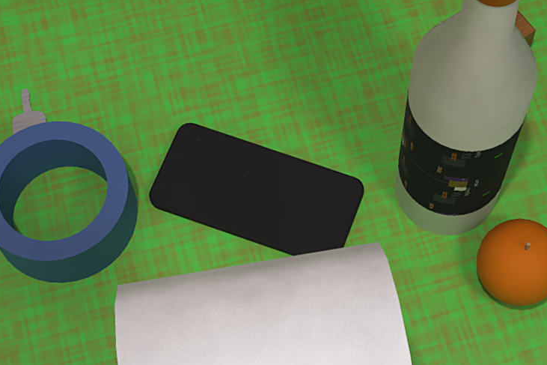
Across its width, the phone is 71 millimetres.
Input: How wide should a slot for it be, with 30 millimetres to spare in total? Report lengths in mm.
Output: 101 millimetres
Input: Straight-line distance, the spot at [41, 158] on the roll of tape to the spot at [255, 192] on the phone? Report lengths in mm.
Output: about 157 millimetres
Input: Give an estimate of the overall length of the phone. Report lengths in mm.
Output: about 147 millimetres
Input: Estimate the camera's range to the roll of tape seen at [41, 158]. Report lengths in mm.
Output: about 890 millimetres
